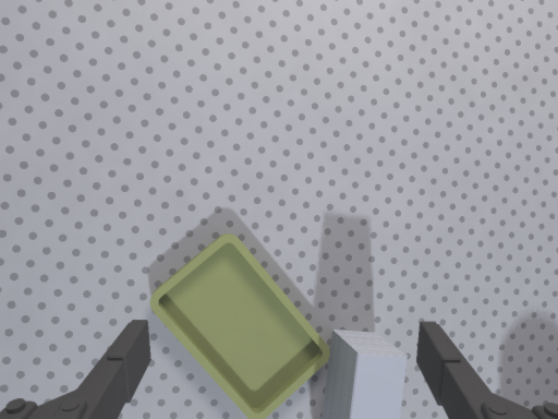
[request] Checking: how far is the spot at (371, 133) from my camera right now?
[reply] 0.368 meters
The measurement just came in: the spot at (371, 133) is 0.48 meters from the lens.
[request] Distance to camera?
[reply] 0.48 meters
